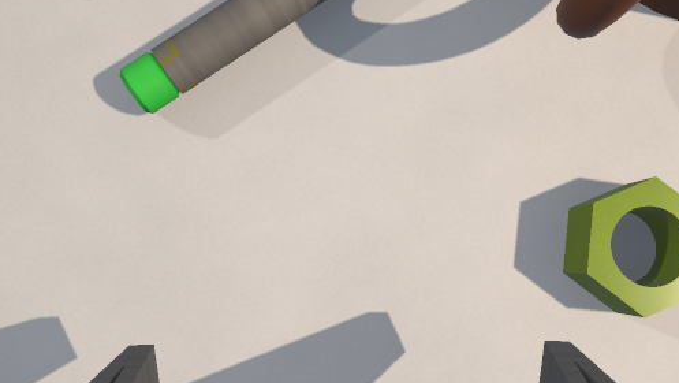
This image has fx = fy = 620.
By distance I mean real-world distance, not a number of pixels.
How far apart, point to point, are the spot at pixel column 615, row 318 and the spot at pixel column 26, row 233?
134mm
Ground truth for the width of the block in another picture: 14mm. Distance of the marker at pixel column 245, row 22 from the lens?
135mm
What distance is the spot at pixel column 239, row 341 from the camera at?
139mm
